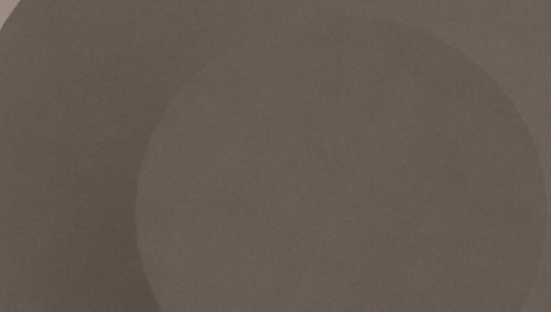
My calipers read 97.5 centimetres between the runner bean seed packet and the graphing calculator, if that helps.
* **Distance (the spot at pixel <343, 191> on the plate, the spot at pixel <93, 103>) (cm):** 5.9
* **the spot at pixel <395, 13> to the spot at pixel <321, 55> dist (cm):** 1.9
